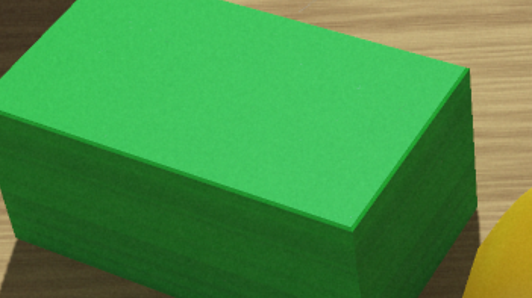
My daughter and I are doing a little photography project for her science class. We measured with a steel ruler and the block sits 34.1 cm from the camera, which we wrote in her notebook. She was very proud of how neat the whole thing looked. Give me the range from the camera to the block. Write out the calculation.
Depth = 34.1 cm (as stated)
No estimate is needed, so the answer is 34.1 cm.
